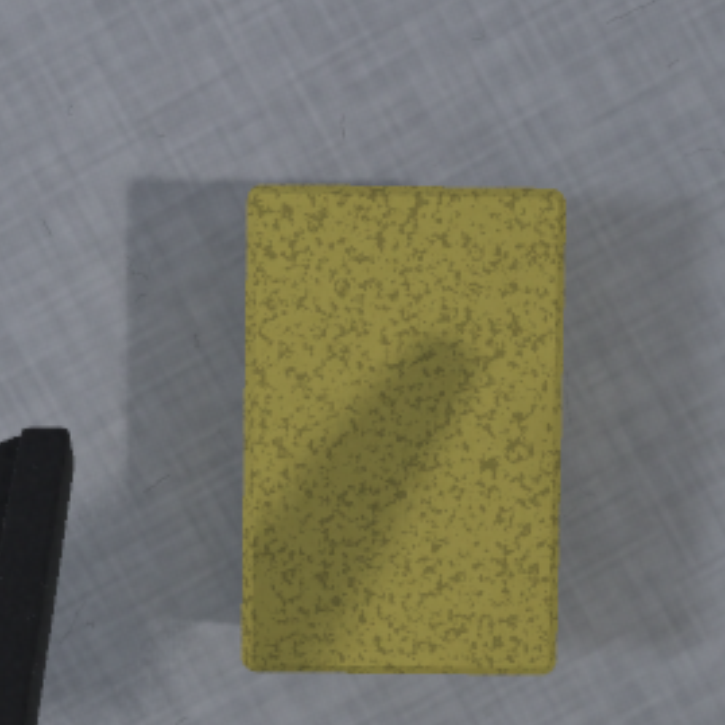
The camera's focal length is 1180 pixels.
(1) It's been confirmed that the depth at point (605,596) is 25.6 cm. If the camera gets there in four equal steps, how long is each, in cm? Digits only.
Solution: 6.4
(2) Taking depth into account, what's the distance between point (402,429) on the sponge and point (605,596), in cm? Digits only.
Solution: 7.1
